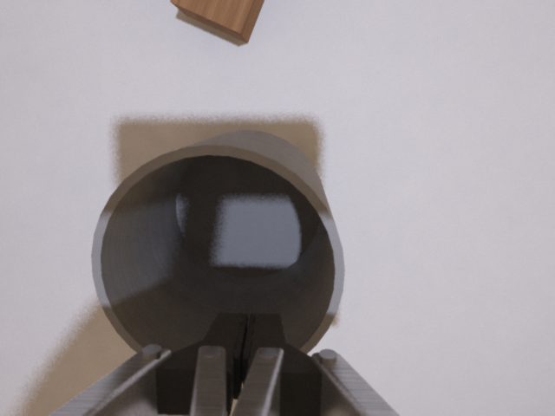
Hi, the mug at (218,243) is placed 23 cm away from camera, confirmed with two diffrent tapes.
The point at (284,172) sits 13 cm from the camera.
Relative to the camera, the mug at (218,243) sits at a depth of 23 cm.
